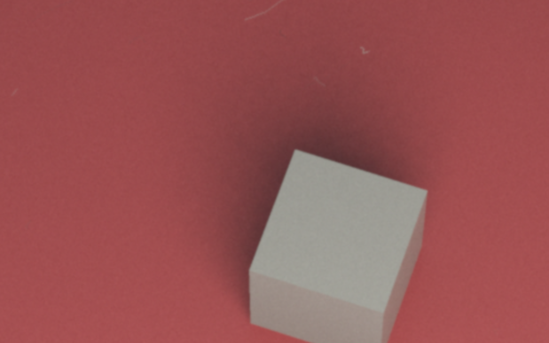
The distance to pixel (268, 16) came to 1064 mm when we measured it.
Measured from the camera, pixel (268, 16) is 1064 mm away.
